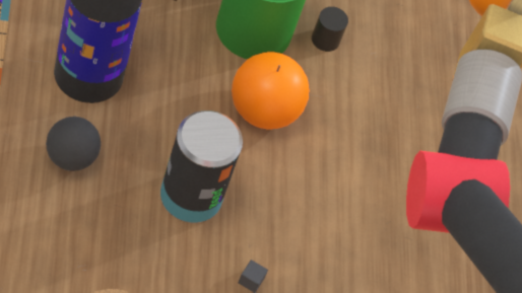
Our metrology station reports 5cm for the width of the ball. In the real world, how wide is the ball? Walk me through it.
Real size ≈ 5.0 cm (given)
So the width is 5.0 cm.
